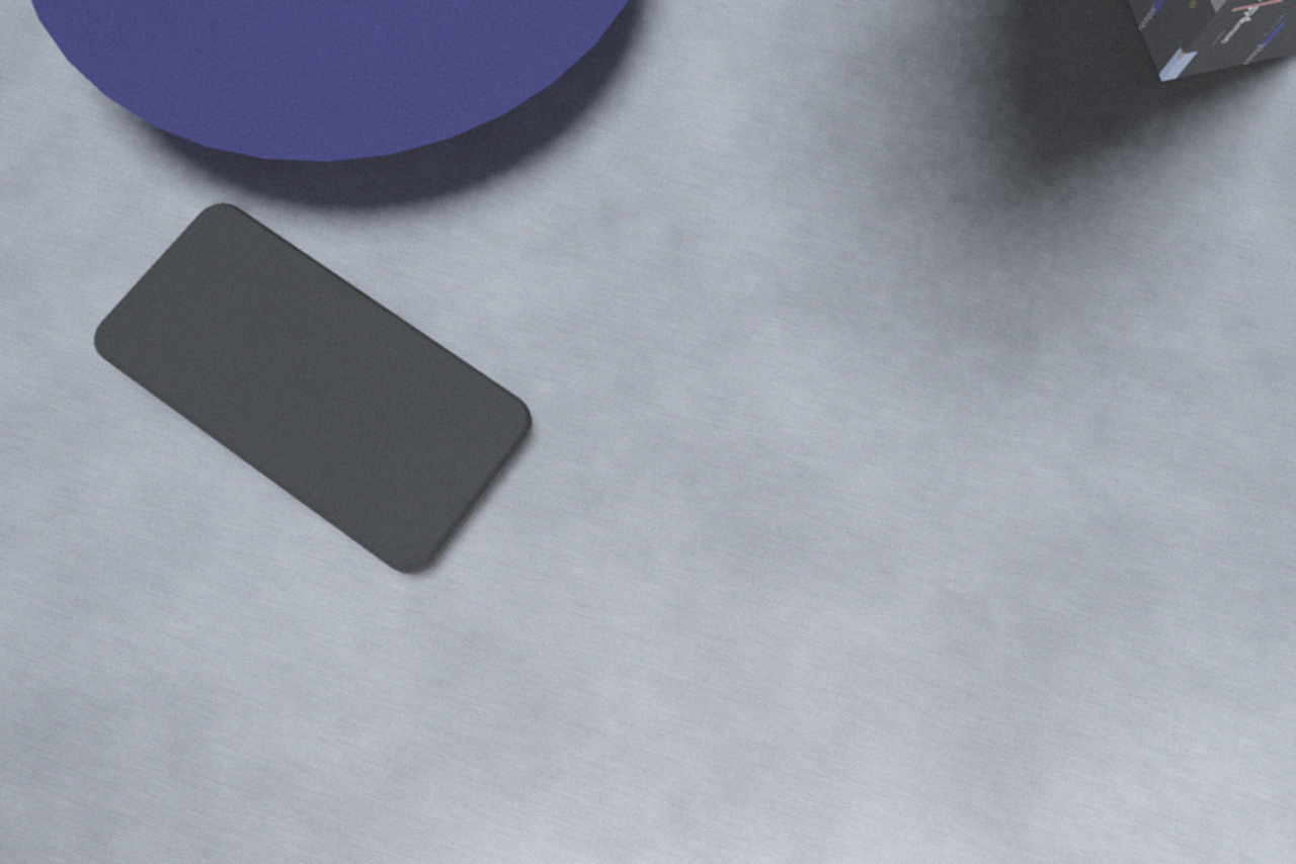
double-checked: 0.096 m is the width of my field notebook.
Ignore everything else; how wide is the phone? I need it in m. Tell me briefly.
Probably around 0.073 m.
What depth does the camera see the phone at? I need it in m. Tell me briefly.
0.37 m, roughly.
